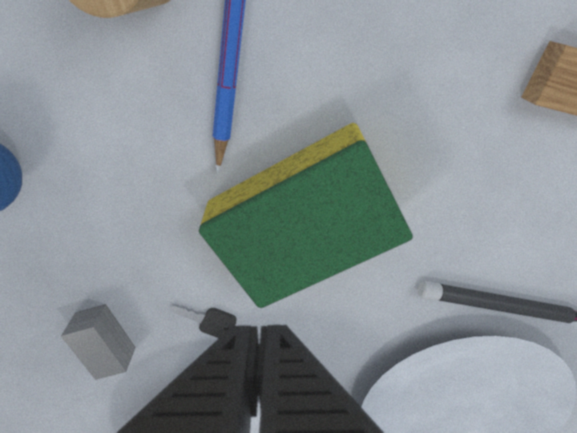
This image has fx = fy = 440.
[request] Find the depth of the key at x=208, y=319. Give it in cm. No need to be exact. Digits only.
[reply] 30
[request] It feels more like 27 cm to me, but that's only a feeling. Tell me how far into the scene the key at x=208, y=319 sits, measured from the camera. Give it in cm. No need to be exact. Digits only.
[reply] 30
